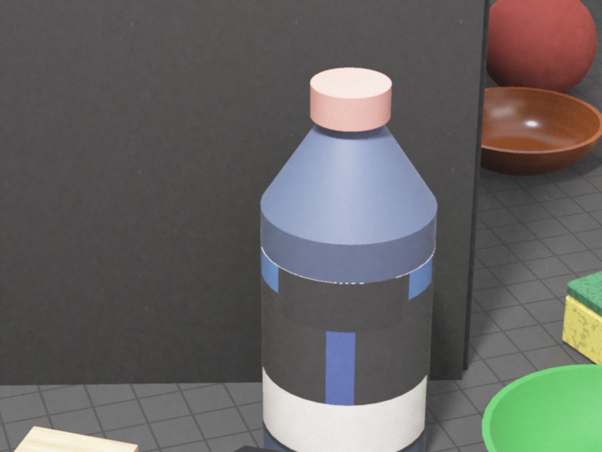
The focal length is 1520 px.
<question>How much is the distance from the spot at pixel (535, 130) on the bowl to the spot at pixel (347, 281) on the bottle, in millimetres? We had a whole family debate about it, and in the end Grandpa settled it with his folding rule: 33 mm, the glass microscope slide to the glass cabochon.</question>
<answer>approximately 381 mm</answer>
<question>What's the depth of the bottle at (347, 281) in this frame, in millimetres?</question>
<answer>approximately 564 mm</answer>
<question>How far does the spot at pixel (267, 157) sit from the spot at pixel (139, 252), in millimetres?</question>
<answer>approximately 71 mm</answer>
